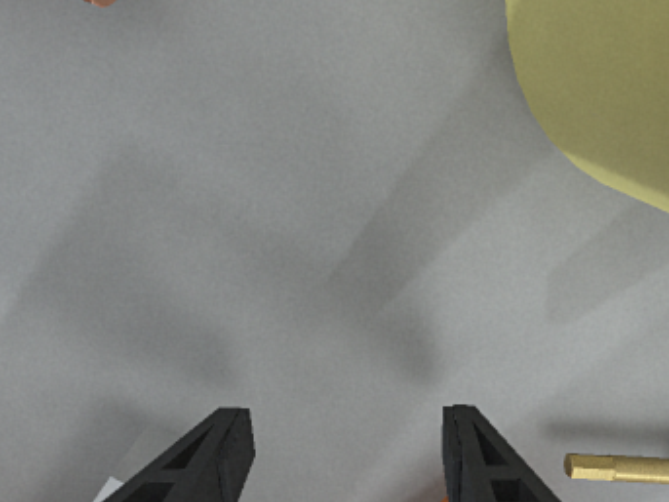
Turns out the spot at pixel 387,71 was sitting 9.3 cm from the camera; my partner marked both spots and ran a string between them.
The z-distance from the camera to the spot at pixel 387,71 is 9.3 cm.
